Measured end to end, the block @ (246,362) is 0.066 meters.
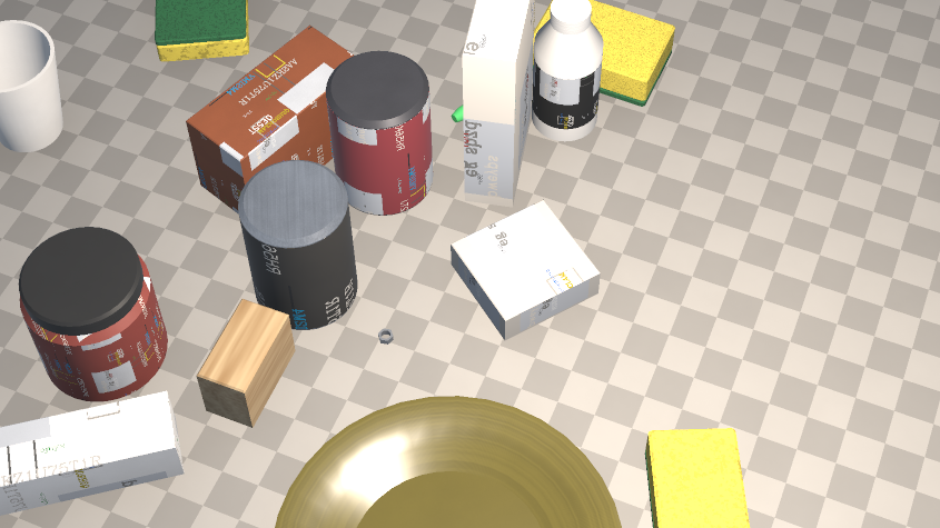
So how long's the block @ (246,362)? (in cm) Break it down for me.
Actual size = 6.6 cm (given)
There's nothing to calculate: the length is 6.6 cm.
